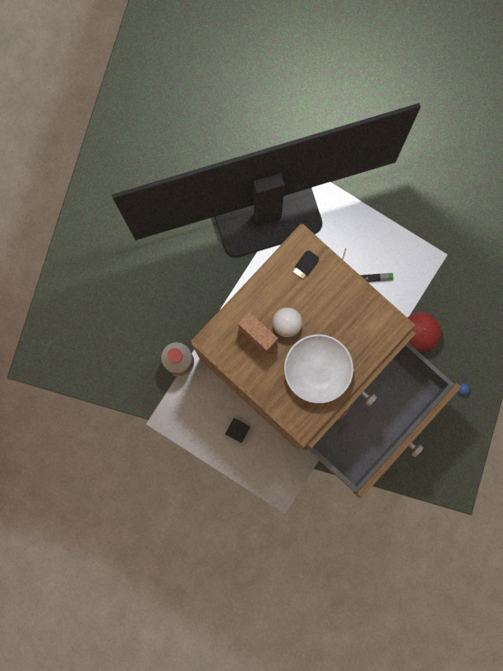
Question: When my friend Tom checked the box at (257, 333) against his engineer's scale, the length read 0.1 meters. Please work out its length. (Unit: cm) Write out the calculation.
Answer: True size = 10.0 cm (as stated)
Answer: 10.0 cm
